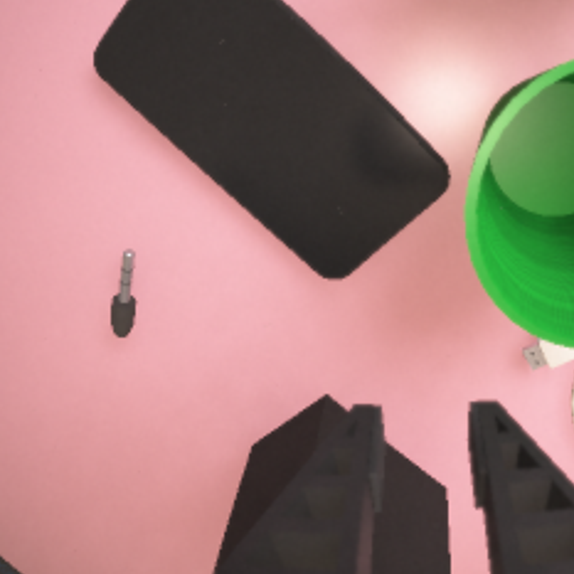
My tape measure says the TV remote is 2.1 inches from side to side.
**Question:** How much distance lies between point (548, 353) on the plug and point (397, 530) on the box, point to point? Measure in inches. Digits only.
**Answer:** 4.6

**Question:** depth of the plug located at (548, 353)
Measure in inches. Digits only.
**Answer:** 8.4

